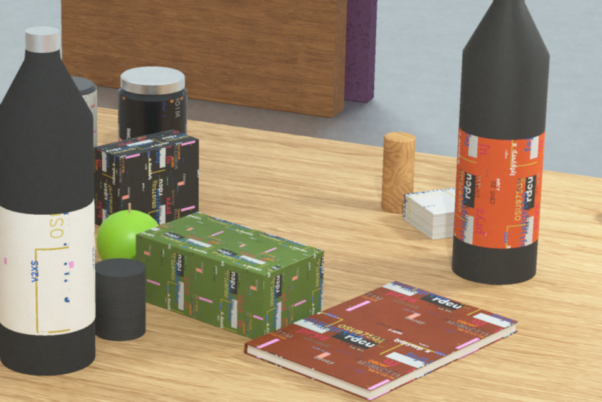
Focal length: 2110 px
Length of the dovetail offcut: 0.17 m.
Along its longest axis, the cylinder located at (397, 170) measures 0.09 m.
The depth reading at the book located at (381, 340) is 1.98 m.
